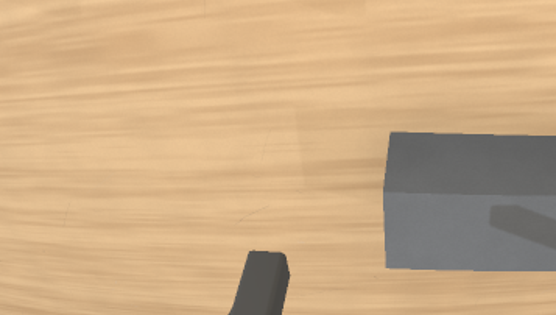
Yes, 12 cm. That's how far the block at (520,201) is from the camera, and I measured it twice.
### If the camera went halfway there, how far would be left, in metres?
0.06 metres

